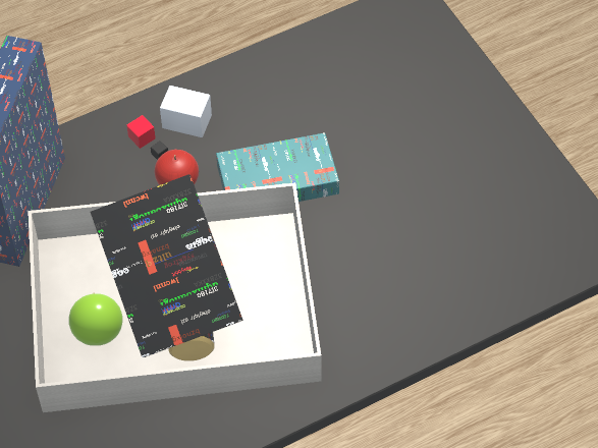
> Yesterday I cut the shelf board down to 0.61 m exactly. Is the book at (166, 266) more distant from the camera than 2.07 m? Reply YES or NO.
YES
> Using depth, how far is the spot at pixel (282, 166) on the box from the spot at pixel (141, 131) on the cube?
0.23 m
